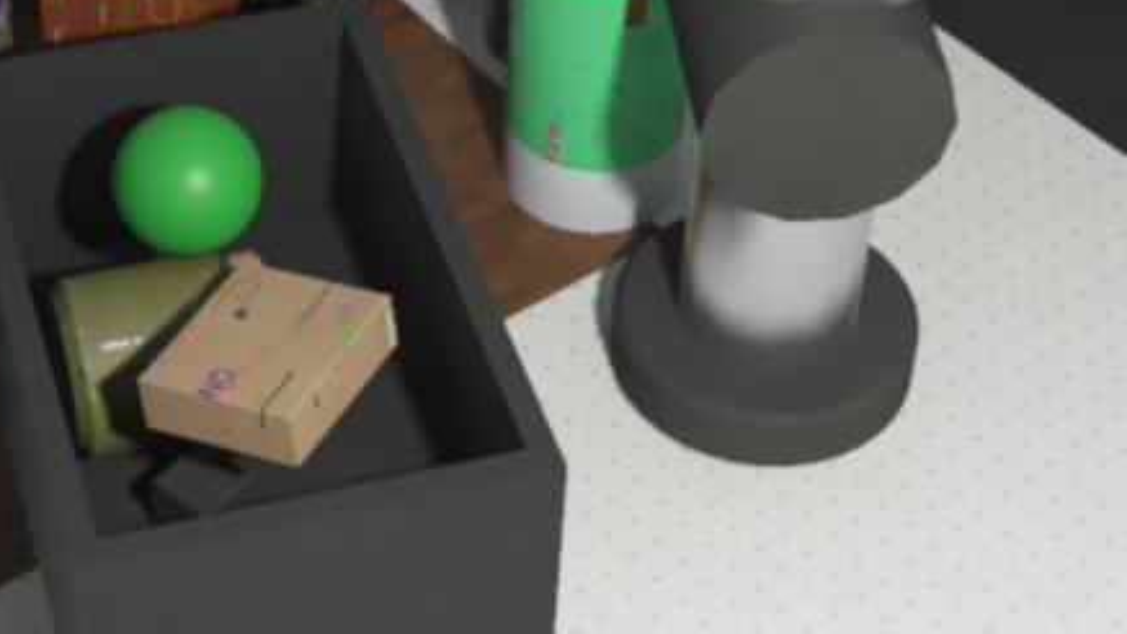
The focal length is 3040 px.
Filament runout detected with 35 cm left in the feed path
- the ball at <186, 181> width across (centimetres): 6
